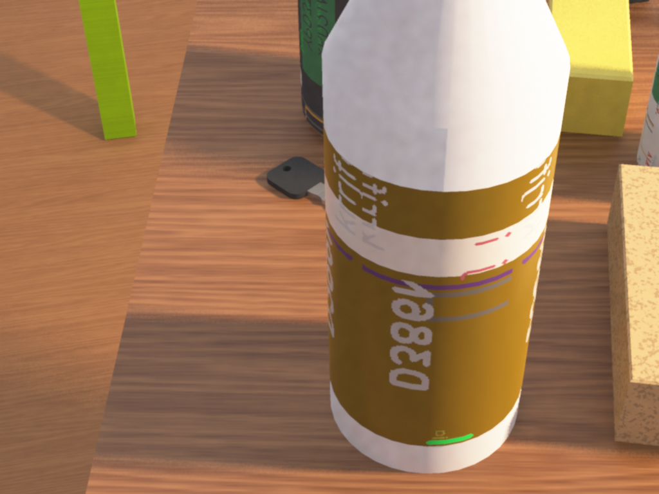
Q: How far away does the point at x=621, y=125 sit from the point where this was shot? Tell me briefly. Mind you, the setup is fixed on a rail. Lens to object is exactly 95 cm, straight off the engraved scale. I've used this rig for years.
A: That's given as 95 cm.
